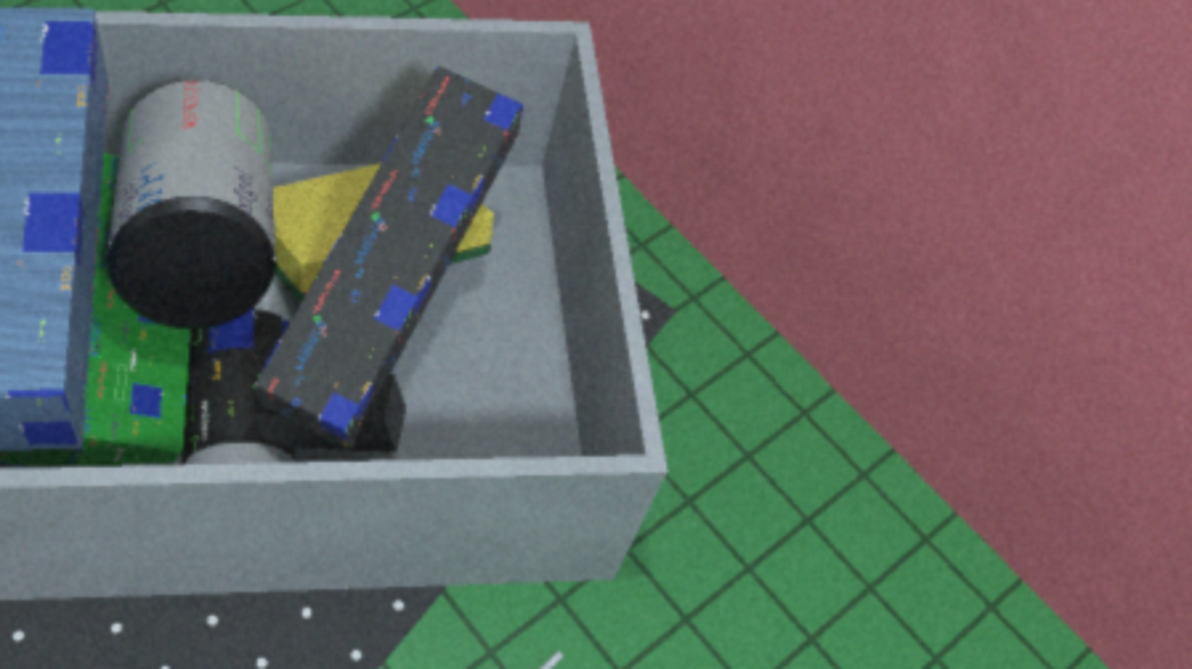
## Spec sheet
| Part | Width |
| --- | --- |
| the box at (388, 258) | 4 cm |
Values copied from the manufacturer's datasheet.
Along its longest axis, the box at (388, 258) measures 14.5 cm.
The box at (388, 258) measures 4 cm across.
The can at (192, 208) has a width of 5.6 cm.
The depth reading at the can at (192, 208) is 51.6 cm.
